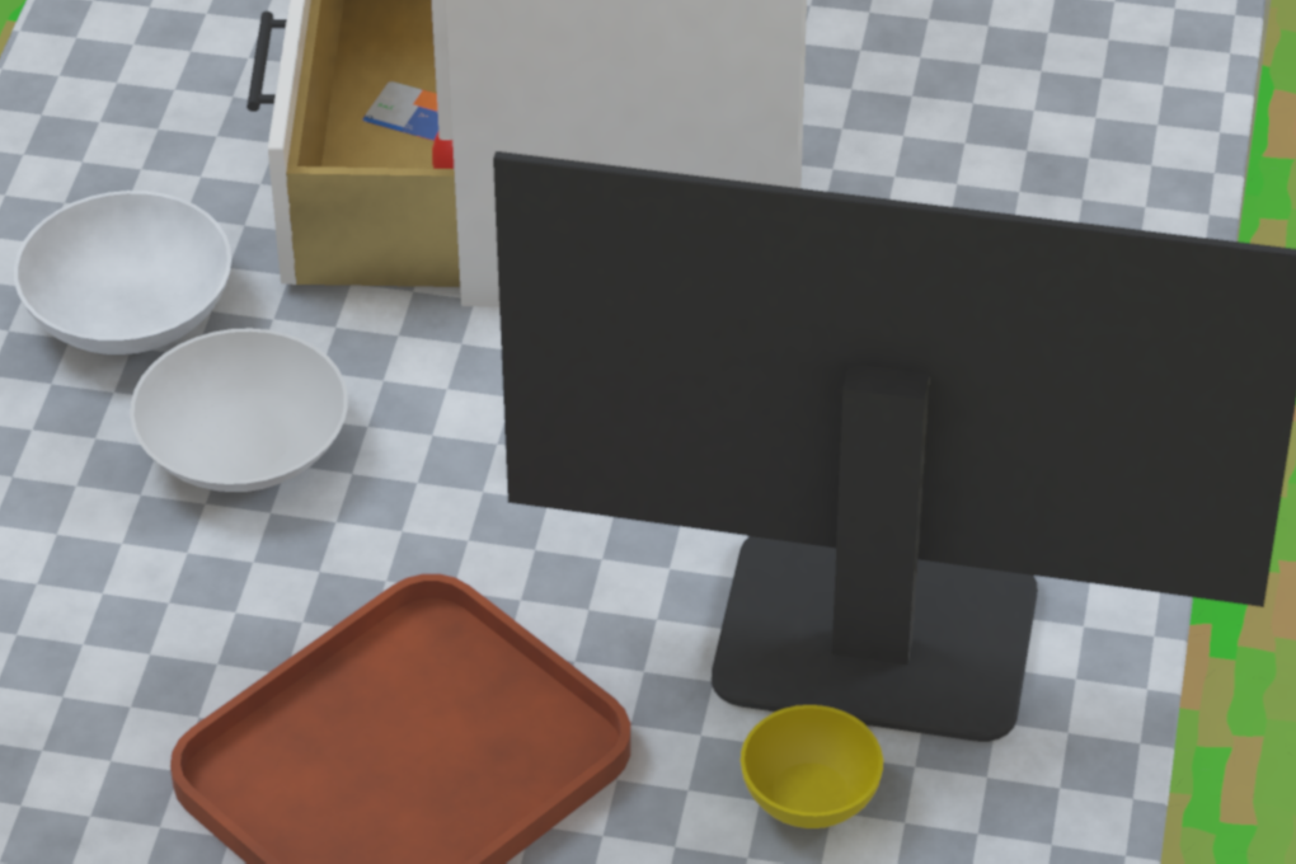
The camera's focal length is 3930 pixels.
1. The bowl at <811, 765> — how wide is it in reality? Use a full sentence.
Edge to edge, the bowl at <811, 765> spans 0.1 m.
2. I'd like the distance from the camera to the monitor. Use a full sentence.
The monitor is at a depth of 2.64 m.
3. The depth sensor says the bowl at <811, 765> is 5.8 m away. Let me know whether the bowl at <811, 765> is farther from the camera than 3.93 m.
yes
